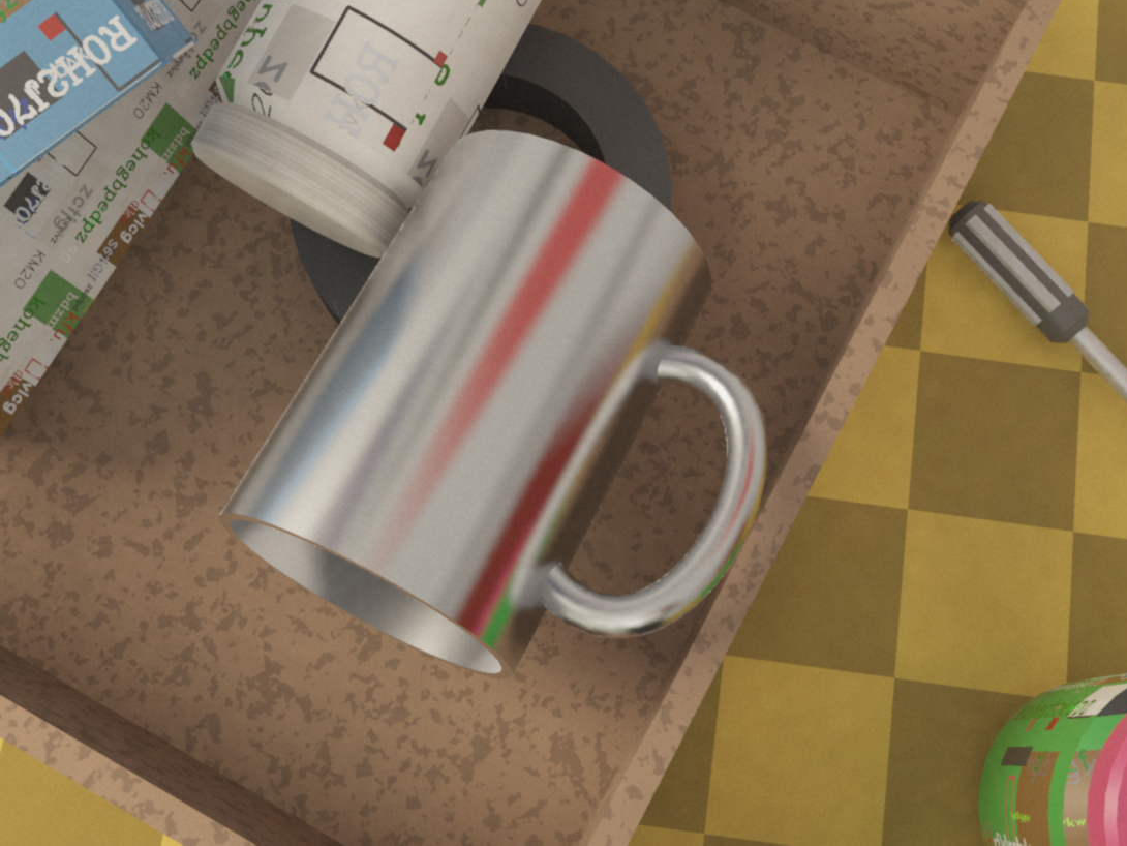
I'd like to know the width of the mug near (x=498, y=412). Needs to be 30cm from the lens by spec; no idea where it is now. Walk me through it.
Distance ≈ 32.5 cm
Opposite edges: (348, 309), (737, 554)
Span in pixels = √((737 − 348)² + (554 − 309)²) = 460 px
Focal length ≈ 1390 px
Physical span = distance × span in pixels / focal length = 32.5 × 460 / 1390 = 10.8 cm
